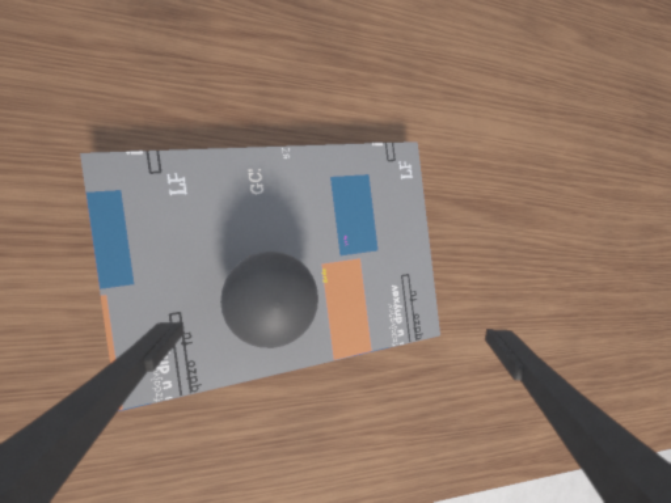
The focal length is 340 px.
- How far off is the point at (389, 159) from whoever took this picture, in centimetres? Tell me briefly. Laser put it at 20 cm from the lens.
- The camera depth at the point at (389, 159) is 20 cm.
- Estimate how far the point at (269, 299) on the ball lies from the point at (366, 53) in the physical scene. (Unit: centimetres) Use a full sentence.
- The segment joining the point at (269, 299) on the ball and the point at (366, 53) has a length of 17 cm.
